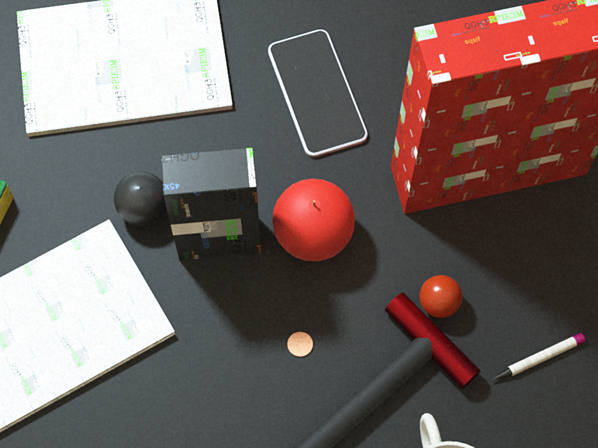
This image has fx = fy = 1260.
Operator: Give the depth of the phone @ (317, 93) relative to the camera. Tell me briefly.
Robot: 54.2 inches.
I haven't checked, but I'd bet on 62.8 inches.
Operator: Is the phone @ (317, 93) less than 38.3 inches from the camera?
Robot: No.
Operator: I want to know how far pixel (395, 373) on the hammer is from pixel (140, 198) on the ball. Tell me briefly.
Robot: Around 12.2 inches, point to point.
